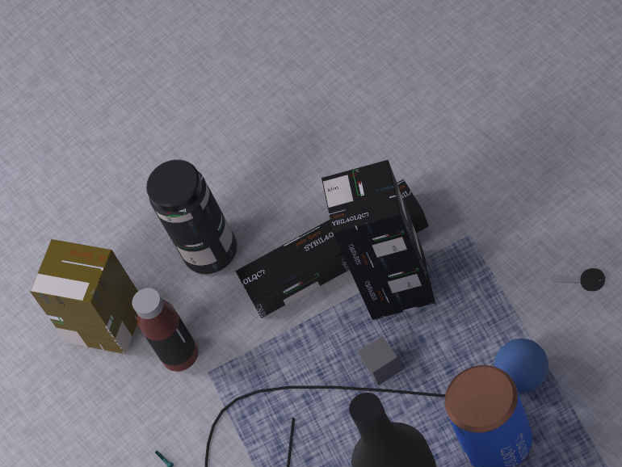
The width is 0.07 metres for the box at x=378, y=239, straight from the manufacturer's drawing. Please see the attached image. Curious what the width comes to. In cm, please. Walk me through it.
True span ≈ 7.0 cm, as given
So the width is 7.0 cm.
